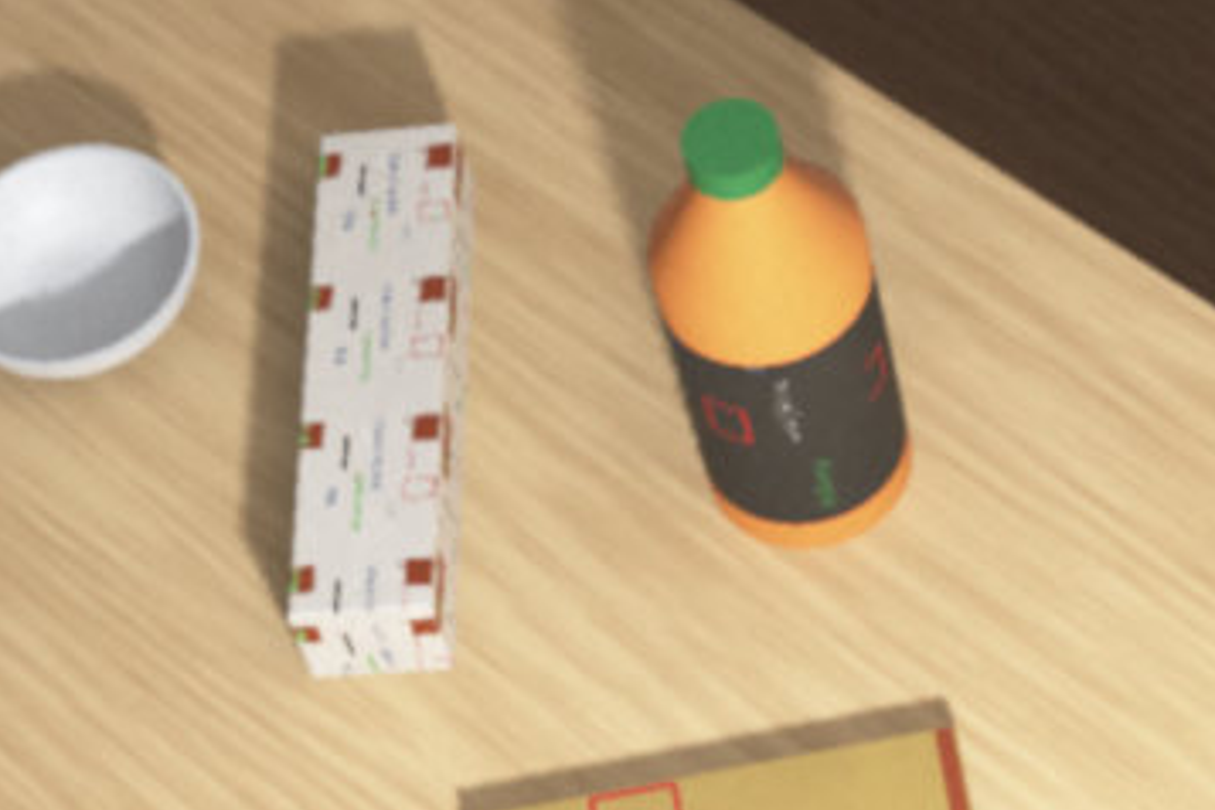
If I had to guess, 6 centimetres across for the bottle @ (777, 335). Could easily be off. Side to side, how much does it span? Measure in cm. 7
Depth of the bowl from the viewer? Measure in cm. 167
